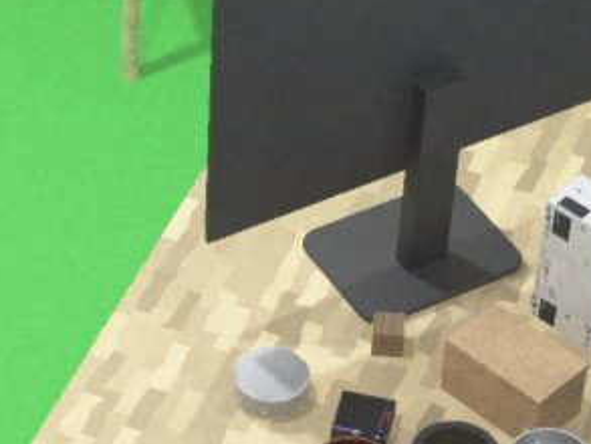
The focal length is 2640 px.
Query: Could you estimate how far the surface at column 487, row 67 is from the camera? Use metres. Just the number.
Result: 2.95
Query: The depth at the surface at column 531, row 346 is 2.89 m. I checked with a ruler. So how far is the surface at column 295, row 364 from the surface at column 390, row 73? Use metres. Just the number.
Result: 0.34
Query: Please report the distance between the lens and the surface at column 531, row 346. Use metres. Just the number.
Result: 2.89
